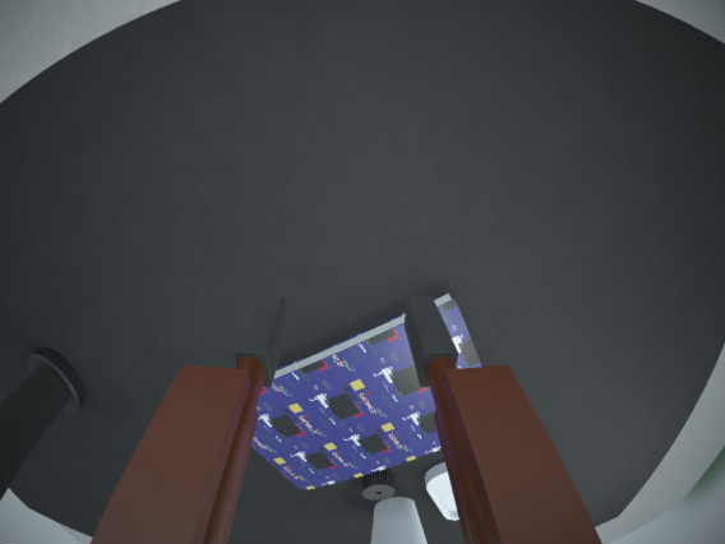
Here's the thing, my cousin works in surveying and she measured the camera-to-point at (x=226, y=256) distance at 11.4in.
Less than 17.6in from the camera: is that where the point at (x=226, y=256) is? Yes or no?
Yes.
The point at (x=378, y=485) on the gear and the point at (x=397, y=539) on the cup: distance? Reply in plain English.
Straight line: 3.7in.
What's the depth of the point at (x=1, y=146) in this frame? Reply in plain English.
The camera is 8.7in from the point at (x=1, y=146).
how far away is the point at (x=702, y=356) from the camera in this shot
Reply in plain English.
It's 15.2in away.
